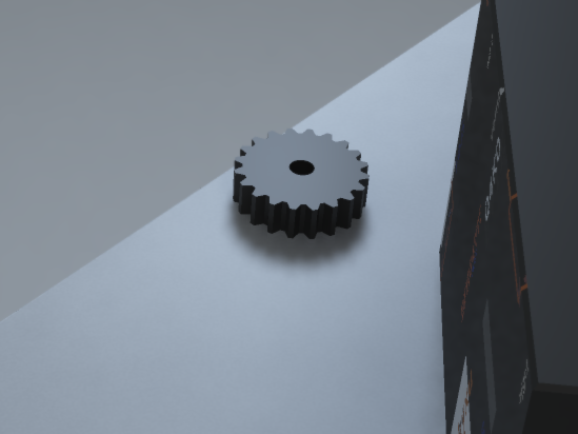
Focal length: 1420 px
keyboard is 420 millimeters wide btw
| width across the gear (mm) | 33 |
